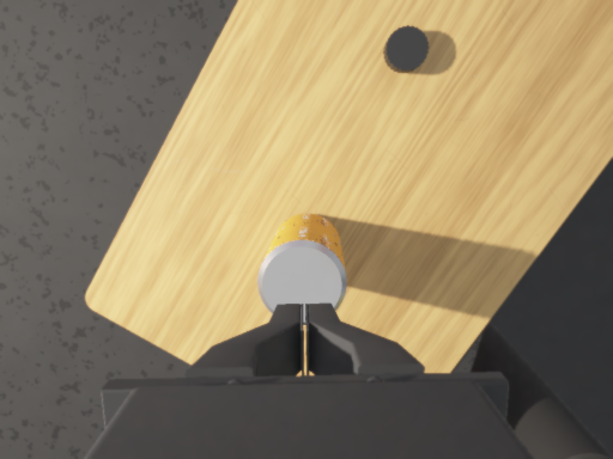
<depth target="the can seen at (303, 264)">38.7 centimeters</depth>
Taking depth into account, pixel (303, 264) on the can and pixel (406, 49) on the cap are 25.8 centimeters apart.
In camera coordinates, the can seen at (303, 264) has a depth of 38.7 centimeters.
